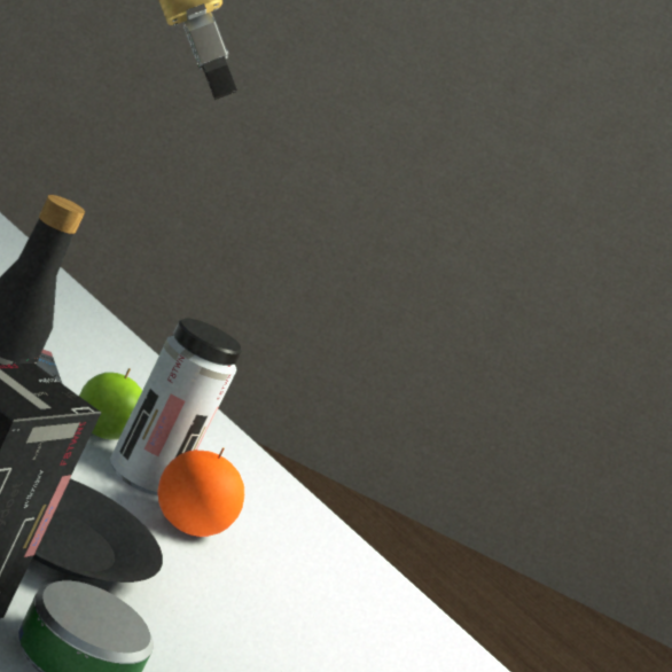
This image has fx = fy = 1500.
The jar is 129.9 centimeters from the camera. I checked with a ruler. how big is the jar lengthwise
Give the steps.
Distance = 129.9 cm (from the question)
Endpoints: (137, 489), (214, 327)
Span in the image = sqrt((214 - 137)^2 + (489 - 327)^2) = 179 px
Actual span = distance * span in the image / focal length = 129.9 * 179 / 1500 = 15.5 cm
